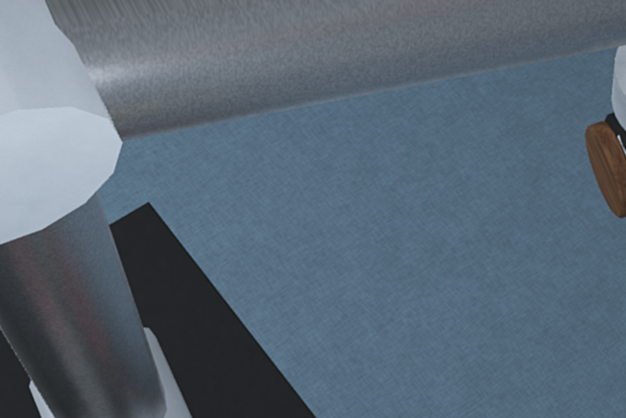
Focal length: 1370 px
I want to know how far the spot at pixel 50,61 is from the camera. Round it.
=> The camera is 56 centimeters from the spot at pixel 50,61.
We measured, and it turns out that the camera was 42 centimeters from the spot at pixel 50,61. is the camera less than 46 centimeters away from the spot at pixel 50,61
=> Yep
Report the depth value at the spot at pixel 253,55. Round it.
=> 47 centimeters from the camera.
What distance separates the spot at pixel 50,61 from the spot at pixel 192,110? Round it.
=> Straight line: 7 centimeters.
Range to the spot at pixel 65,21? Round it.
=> Depth: 44 centimeters.
